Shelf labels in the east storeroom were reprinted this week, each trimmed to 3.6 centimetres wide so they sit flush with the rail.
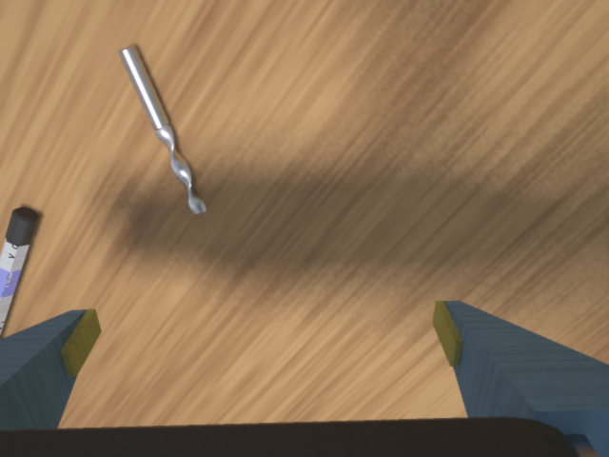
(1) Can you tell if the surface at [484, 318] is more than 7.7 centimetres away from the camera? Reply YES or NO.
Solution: YES
